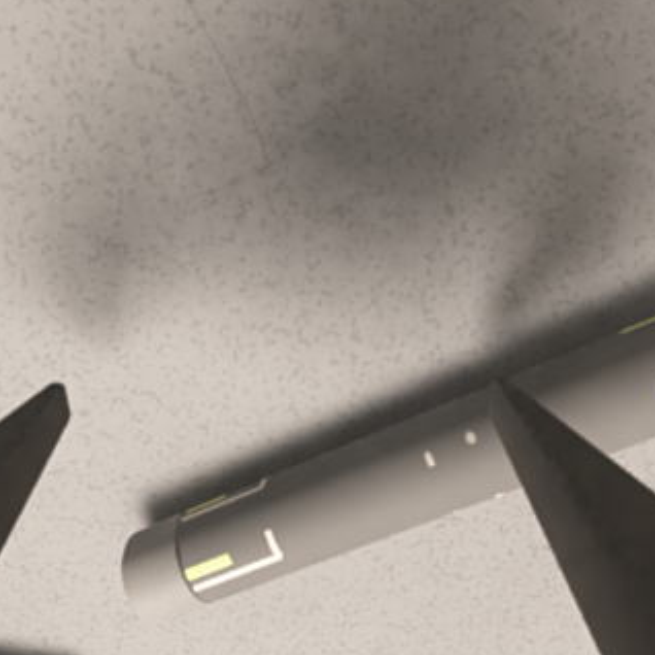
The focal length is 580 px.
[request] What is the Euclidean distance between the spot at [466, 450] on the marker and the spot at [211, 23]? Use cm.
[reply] 7.8 cm
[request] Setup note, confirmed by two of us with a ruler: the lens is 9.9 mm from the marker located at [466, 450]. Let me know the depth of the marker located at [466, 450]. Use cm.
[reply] That 9.9 mm doesn't fit this picture. I'd estimate 9.9 cm.
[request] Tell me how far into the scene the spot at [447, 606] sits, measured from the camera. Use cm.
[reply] 13.9 cm
